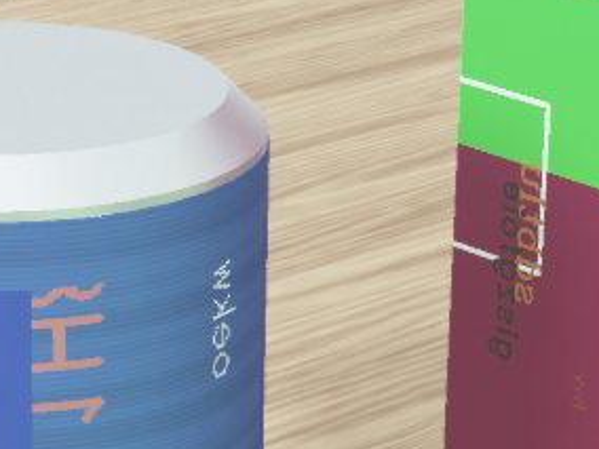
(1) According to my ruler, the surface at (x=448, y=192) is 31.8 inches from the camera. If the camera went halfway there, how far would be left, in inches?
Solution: It works out to 15.9 inches.
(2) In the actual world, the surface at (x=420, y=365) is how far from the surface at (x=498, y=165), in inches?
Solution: It comes to 10.8 inches.
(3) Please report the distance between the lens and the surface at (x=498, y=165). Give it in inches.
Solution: That's 16.4 inches.
